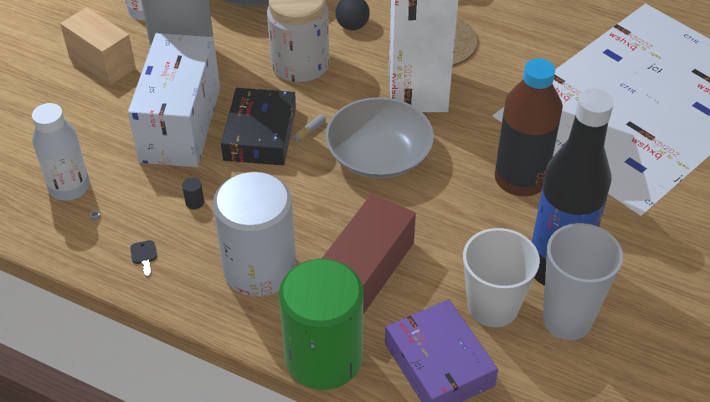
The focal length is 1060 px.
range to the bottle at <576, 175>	37 in
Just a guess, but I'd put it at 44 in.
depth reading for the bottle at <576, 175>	37 in
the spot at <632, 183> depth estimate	45 in
